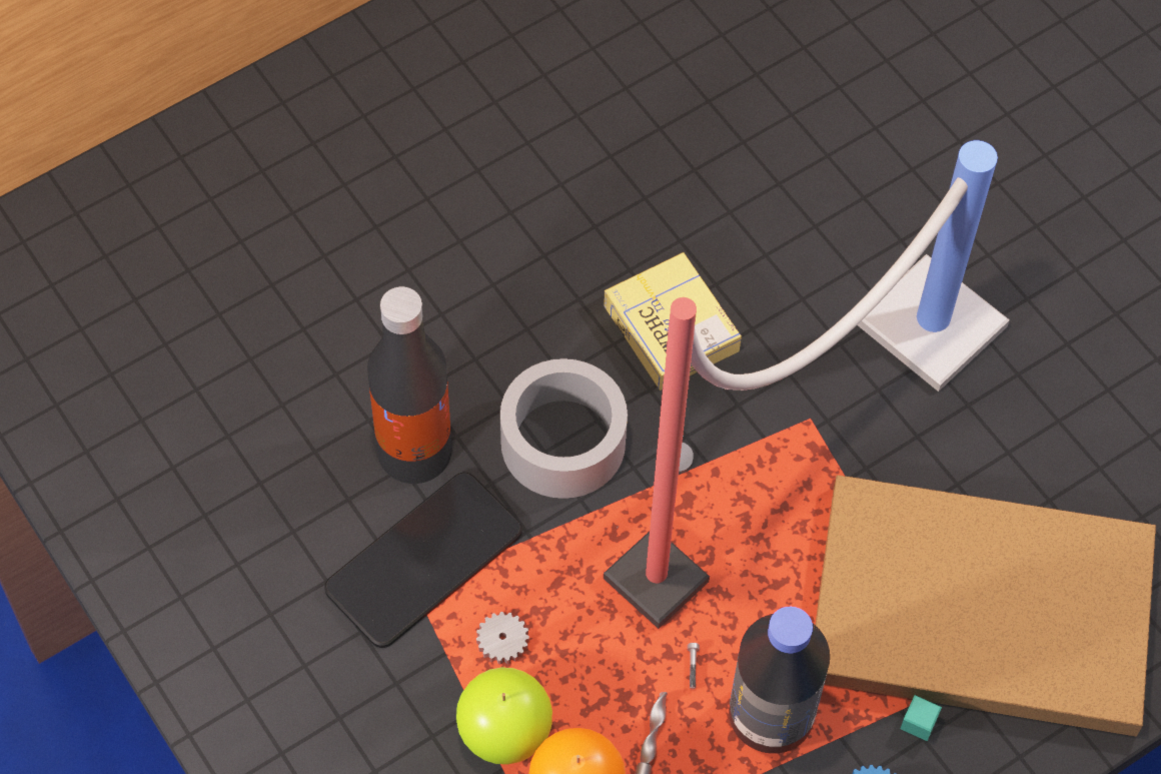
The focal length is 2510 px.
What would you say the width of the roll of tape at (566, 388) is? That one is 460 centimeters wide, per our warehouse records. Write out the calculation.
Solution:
460 centimeters can't be right, so I'll go by the picture.
Depth ≈ 197.1 cm
Edge pixels: (500, 428), (626, 428)
Span in pixels = 626 - 500 = 126 px
Actual span = depth × span in pixels / focal length = 197.1 × 126 / 2510 = 9.9 cm
